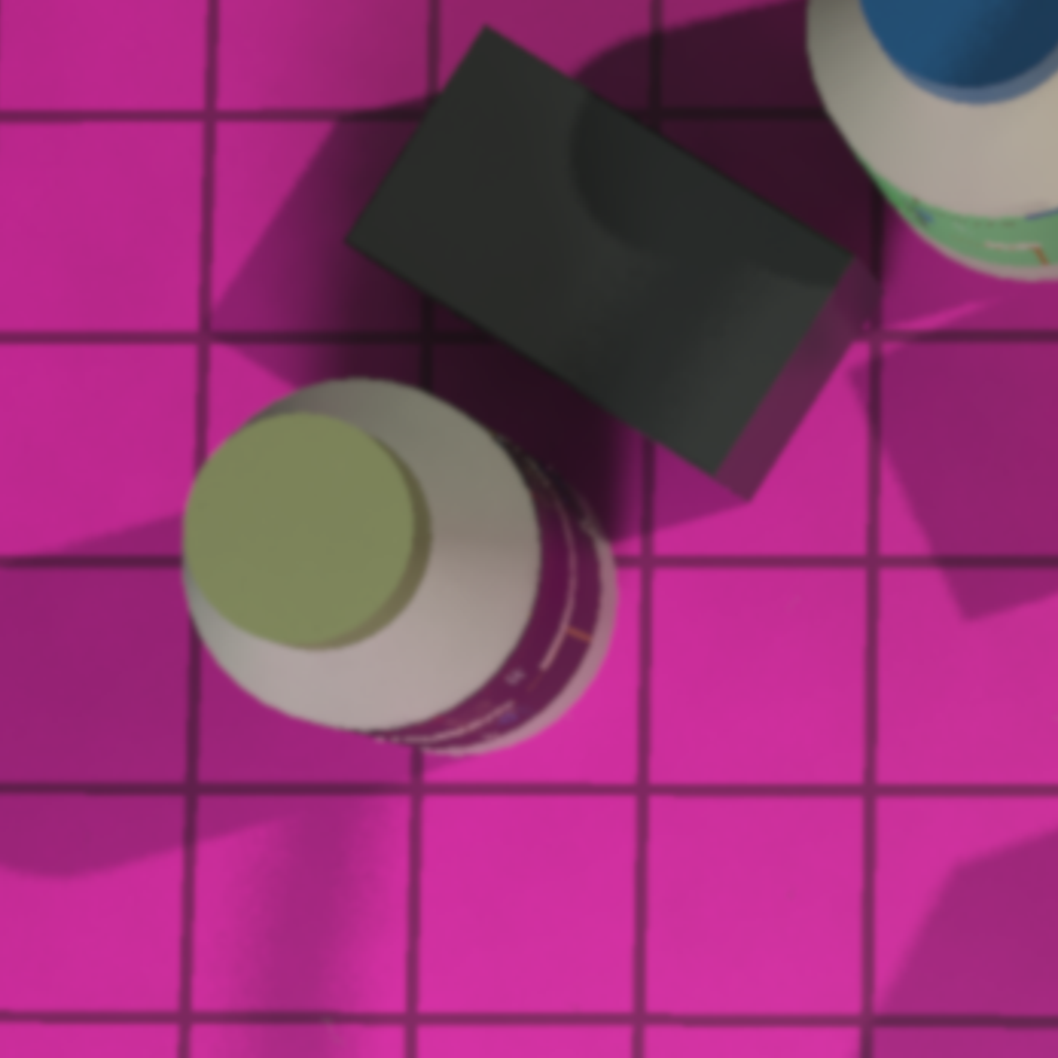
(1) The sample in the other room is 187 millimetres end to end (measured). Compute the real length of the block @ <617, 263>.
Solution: 71 millimetres
